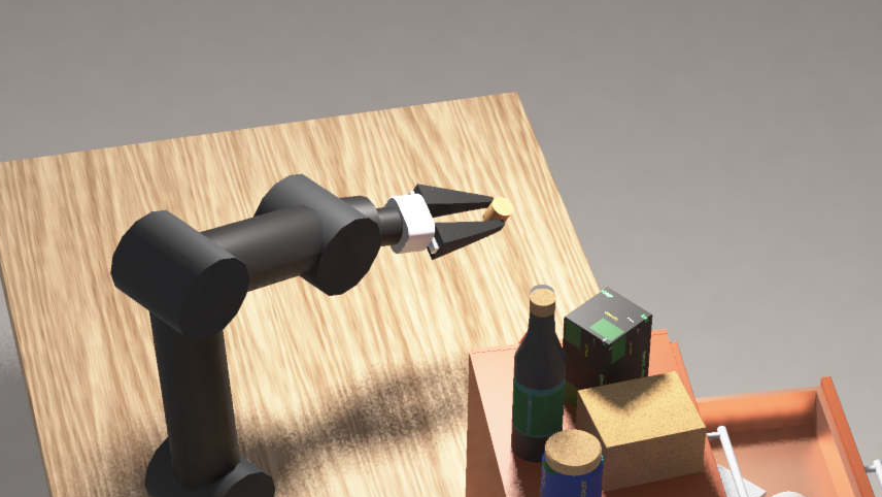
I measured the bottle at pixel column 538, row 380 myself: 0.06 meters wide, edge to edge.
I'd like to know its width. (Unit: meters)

0.06 meters

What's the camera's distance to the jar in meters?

about 3.99 meters

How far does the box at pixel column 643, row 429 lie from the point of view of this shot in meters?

about 4.12 meters

